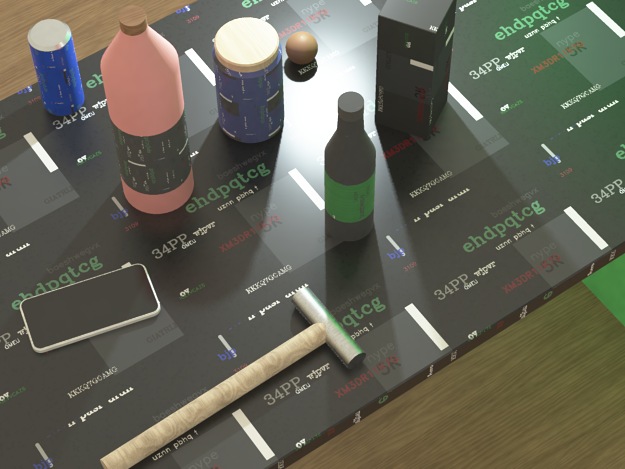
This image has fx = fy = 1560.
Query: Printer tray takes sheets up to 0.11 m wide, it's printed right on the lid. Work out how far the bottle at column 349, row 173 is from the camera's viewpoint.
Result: 1.79 m
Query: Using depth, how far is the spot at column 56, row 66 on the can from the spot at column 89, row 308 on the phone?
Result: 0.31 m
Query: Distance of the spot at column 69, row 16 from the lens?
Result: 3.15 m
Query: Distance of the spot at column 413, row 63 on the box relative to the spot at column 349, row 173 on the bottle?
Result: 0.18 m
